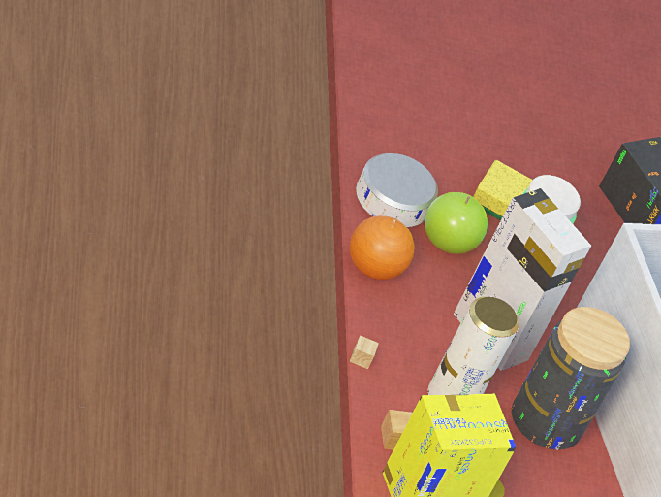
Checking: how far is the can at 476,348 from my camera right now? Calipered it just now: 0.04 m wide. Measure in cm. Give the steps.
Actual span = 4.0 cm (as stated)
Opposite edges: (452, 340), (498, 364)
Span in the image = √((498 − 452)² + (364 − 340)²) = 52 px
Focal length ≈ 2720 px
Distance from the camera = focal length × actual span / span in the image = 2720 × 4.0 / 52 = 209.2 cm
